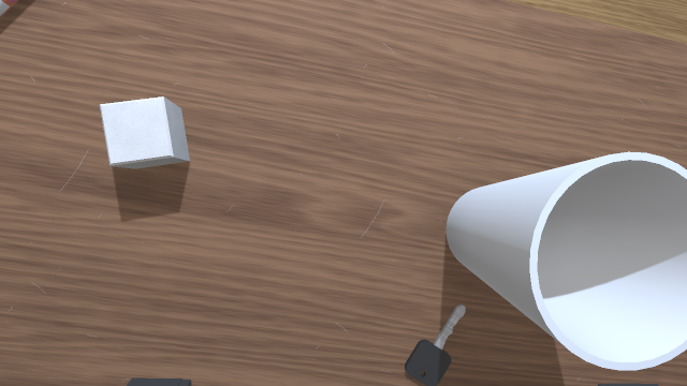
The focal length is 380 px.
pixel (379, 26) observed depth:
249 millimeters
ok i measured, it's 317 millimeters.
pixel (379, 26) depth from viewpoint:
317 millimeters
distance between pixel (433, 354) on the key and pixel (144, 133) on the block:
279 millimeters
